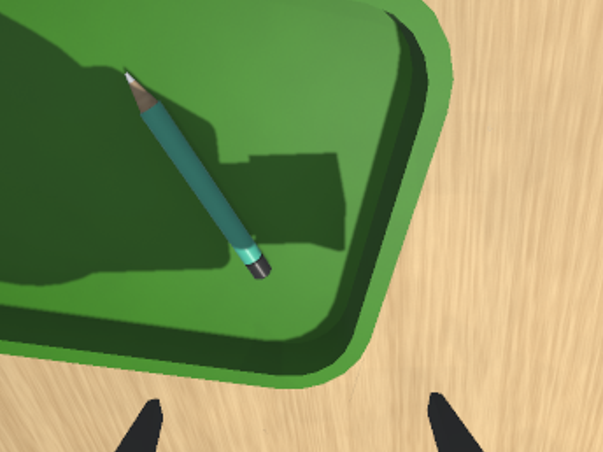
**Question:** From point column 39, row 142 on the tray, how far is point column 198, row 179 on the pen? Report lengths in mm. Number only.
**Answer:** 60

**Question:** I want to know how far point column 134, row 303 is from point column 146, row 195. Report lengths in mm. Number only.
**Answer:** 52

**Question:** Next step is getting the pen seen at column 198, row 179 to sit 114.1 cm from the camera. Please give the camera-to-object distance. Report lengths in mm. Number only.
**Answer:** 190

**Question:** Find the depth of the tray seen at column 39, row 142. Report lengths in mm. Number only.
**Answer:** 190

